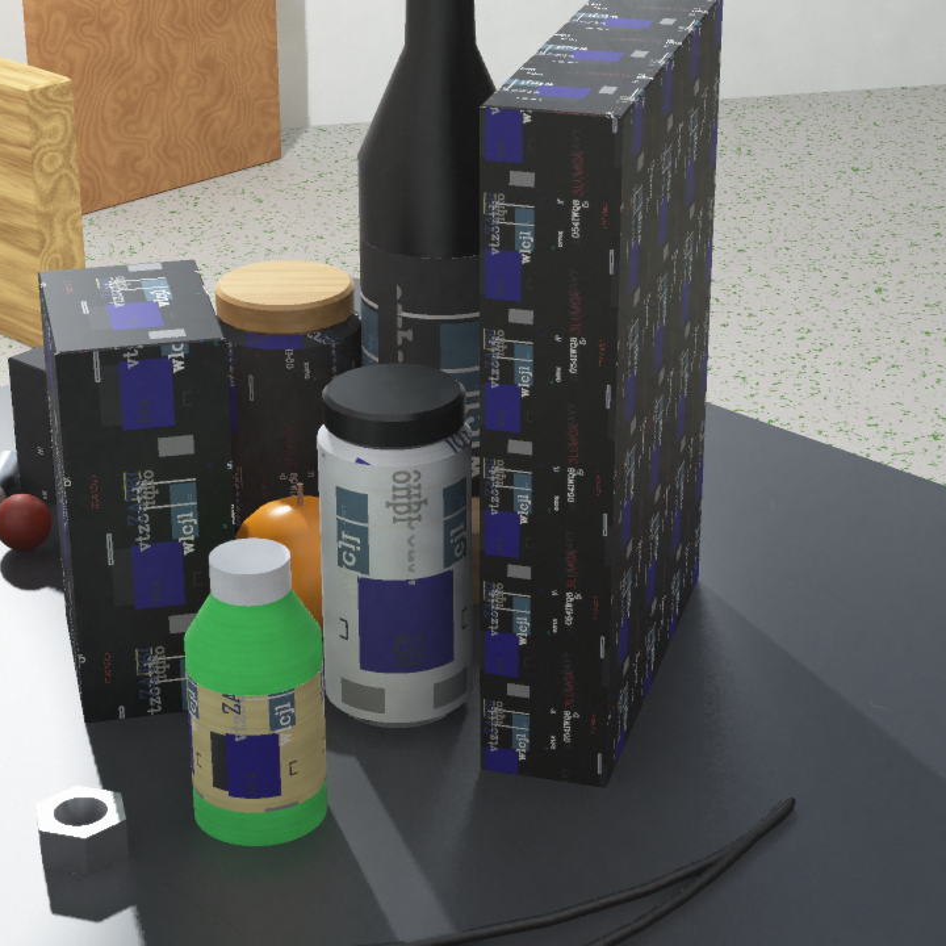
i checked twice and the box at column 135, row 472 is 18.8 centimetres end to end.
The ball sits 112 centimetres from the camera.
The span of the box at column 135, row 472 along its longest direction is 18.8 centimetres.
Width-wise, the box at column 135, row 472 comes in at 6.9 centimetres.
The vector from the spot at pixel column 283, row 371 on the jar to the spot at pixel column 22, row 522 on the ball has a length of 14.4 centimetres.
